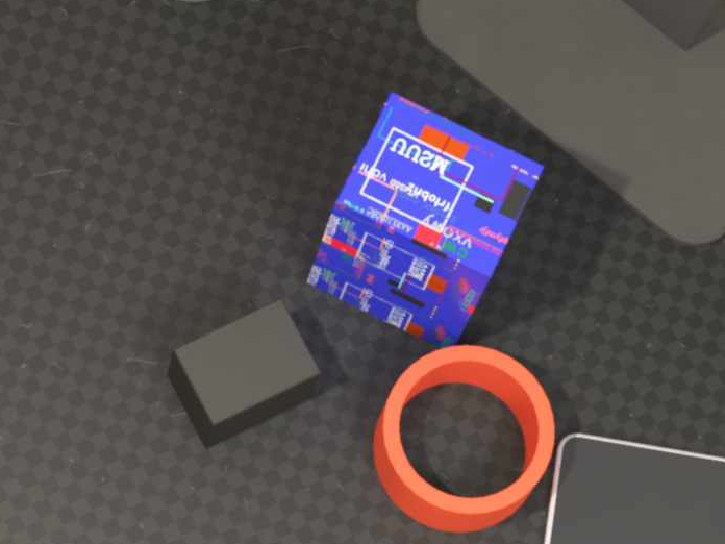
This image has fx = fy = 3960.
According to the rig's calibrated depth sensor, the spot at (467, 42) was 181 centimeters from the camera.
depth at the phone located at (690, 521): 176 centimeters
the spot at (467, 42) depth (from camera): 181 centimeters
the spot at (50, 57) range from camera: 180 centimeters
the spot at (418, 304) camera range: 173 centimeters
